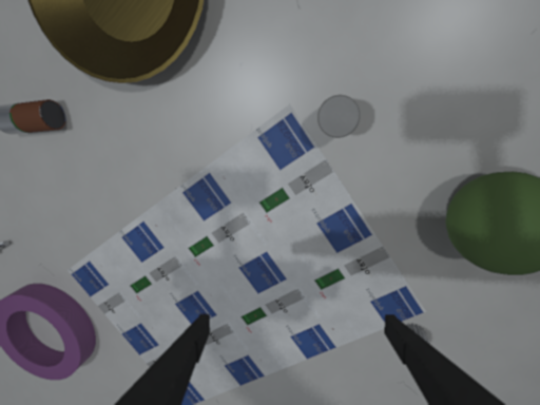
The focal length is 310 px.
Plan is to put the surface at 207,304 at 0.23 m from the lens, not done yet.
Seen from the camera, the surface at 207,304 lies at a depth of 0.311 m.
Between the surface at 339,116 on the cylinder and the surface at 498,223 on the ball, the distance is 0.109 m.
